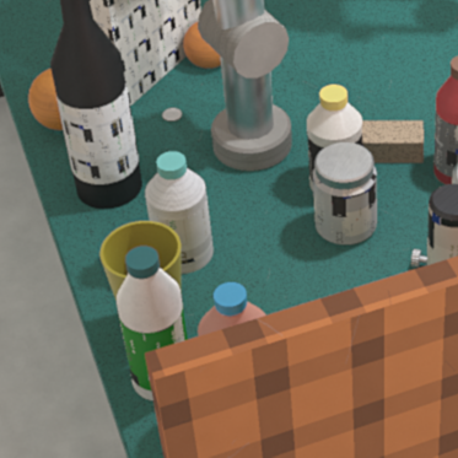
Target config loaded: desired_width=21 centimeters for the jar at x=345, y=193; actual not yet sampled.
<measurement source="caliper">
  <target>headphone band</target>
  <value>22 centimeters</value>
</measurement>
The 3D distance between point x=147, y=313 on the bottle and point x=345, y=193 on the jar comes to 28 centimeters.
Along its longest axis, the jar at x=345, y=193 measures 11 centimeters.
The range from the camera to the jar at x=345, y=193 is 148 centimeters.
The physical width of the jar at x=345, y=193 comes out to 7 centimeters.
